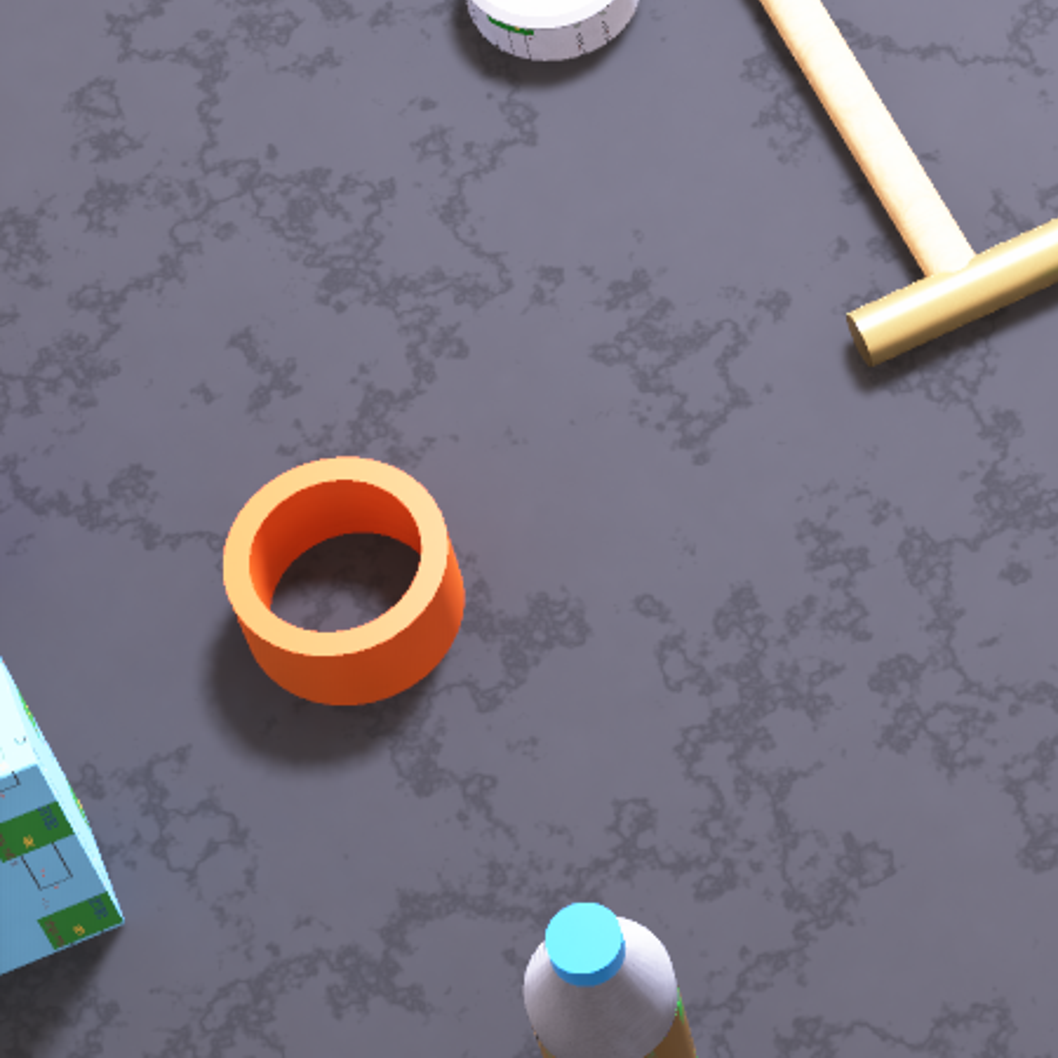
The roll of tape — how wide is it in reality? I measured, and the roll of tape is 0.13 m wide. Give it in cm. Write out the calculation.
Real size ≈ 13.0 cm (given)
So the width is 13.0 cm.
